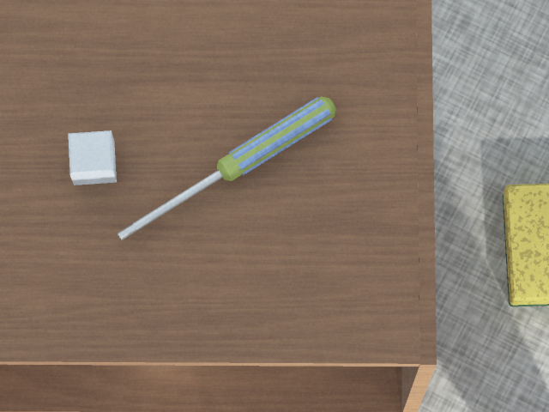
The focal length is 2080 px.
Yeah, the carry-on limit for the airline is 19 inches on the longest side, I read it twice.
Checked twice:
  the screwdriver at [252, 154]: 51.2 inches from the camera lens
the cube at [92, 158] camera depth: 50.7 inches
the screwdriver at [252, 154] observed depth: 51.2 inches
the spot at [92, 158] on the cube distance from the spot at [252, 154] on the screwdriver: 3.9 inches
